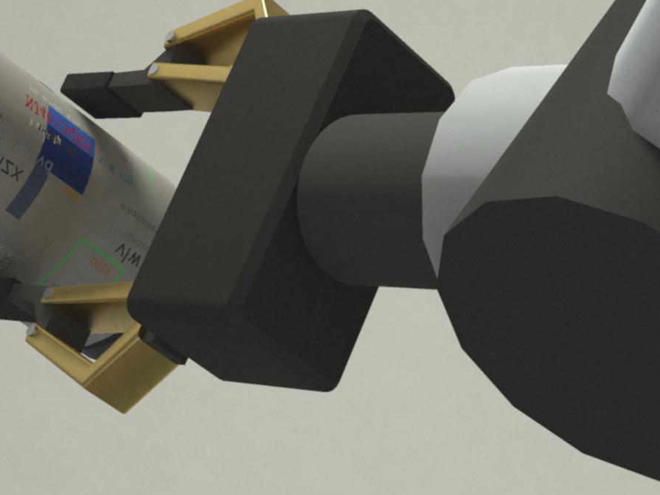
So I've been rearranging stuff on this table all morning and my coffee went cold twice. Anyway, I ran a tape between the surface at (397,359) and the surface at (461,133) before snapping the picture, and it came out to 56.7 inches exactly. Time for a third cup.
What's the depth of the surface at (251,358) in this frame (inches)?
21.5 inches.
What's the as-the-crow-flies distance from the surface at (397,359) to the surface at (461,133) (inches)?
56.7 inches.
